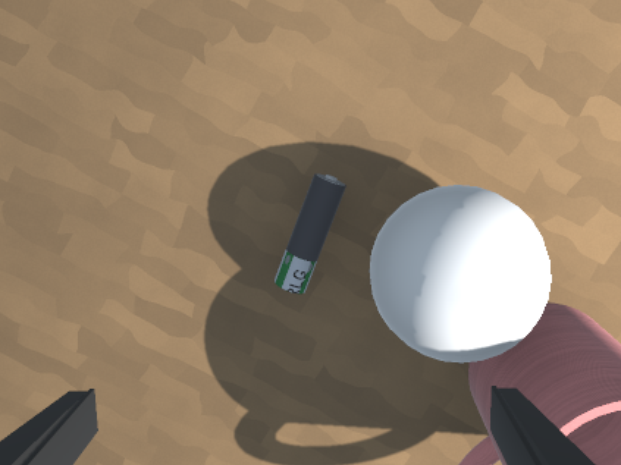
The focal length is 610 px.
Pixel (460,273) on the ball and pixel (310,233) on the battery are 2.9 in apart.
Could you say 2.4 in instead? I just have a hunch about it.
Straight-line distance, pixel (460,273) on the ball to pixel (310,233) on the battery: 2.9 in.
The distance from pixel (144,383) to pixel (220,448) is 1.9 in.
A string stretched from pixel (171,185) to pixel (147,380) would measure 3.6 in.
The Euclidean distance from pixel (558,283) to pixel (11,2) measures 10.3 in.
